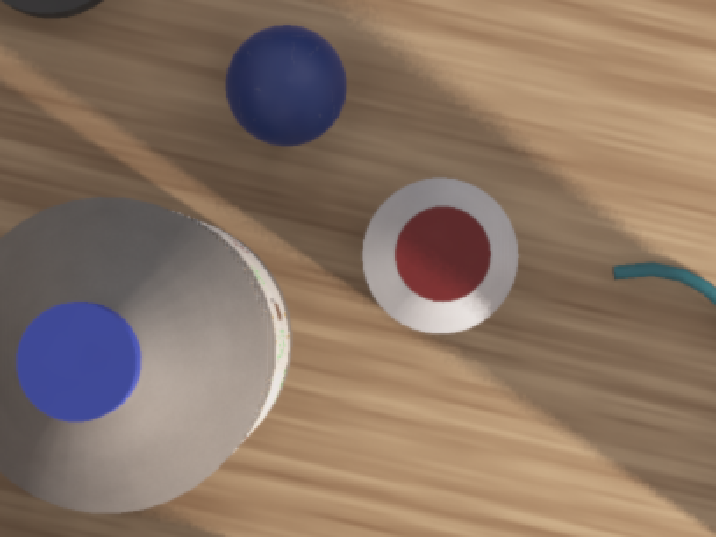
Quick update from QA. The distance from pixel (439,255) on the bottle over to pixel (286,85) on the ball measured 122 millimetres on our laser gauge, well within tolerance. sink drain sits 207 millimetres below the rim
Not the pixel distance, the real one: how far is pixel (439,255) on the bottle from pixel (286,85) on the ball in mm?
122 millimetres
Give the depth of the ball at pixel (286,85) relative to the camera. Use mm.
974 millimetres
